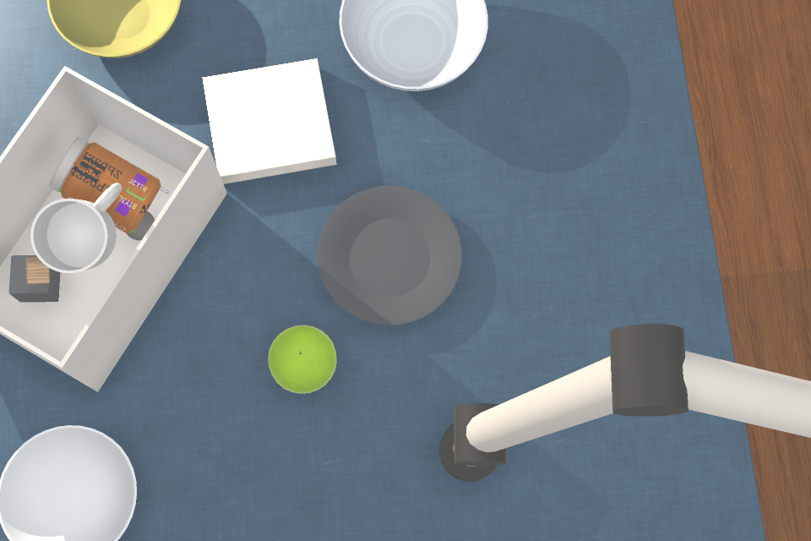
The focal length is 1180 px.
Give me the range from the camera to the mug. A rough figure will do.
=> 1.4 metres
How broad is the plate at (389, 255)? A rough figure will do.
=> 0.2 metres
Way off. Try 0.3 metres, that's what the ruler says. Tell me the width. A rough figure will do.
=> 0.3 metres
